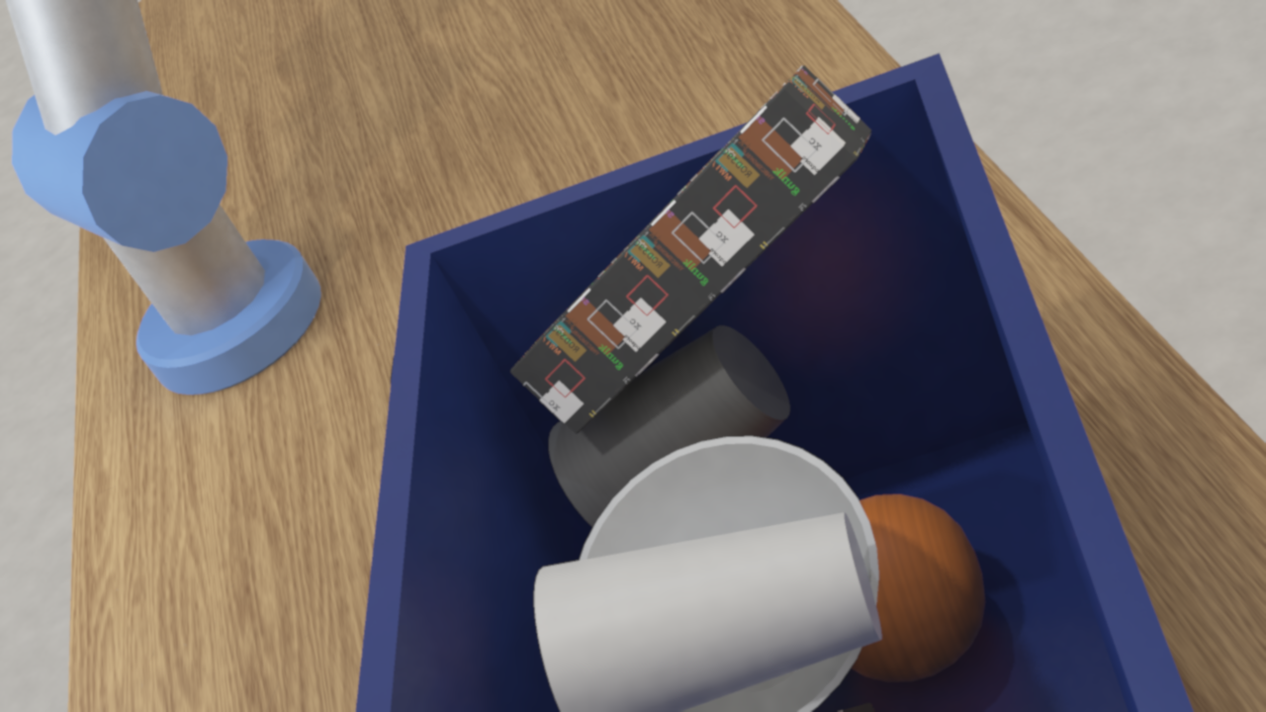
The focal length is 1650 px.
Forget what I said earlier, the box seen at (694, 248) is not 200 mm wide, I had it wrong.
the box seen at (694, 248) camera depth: 690 mm
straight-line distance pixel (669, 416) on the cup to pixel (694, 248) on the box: 88 mm
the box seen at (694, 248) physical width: 42 mm
